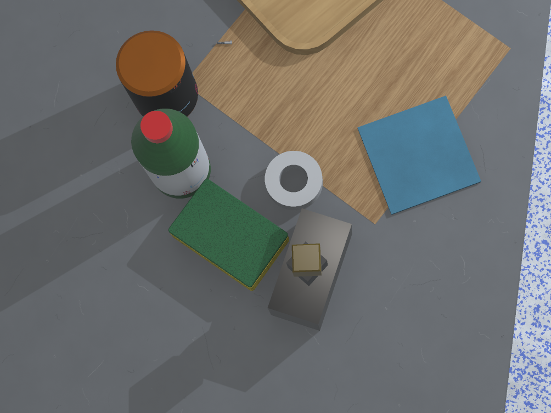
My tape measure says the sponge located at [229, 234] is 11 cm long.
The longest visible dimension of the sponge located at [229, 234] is 11 cm.
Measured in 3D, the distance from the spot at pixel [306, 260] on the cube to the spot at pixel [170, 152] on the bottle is 16.6 cm.
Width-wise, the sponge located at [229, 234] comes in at 7.1 cm.
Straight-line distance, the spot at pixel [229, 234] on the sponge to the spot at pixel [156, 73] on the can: 17.9 cm.
